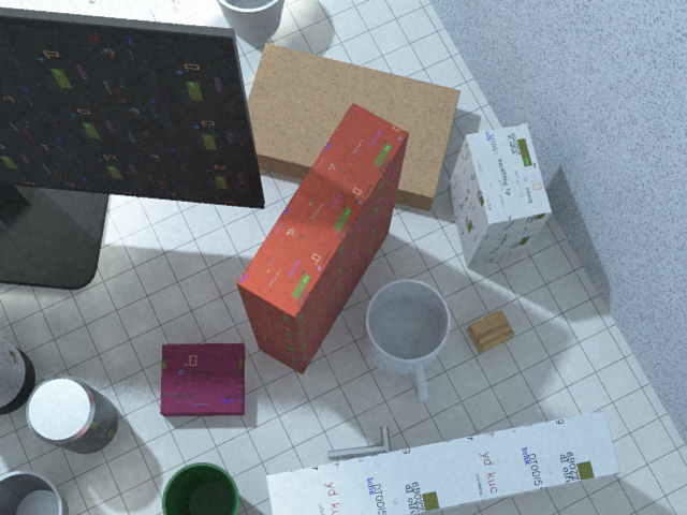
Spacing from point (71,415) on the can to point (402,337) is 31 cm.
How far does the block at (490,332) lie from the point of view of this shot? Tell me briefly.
93.2 cm from the camera.

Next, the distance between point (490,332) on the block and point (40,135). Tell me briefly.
I get 43.1 cm.

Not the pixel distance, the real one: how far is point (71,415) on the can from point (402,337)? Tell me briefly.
From what you told me, 31 cm.

